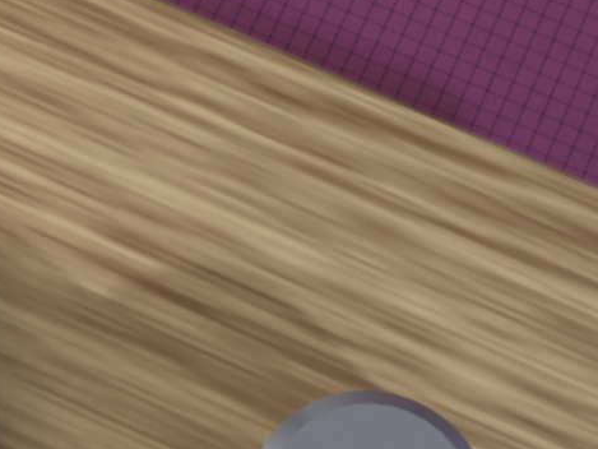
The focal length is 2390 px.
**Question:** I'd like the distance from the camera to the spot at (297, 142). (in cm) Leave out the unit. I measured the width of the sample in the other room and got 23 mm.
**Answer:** 68

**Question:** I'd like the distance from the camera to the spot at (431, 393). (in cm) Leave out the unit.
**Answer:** 65.9

